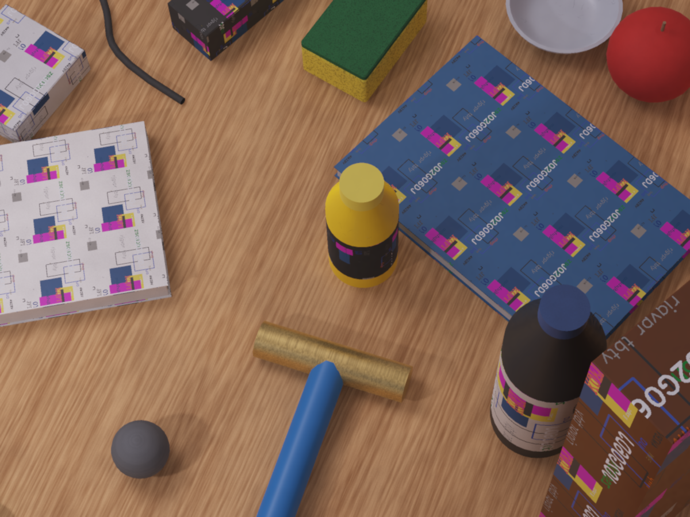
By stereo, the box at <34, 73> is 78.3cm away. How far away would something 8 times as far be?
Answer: 626.4cm.
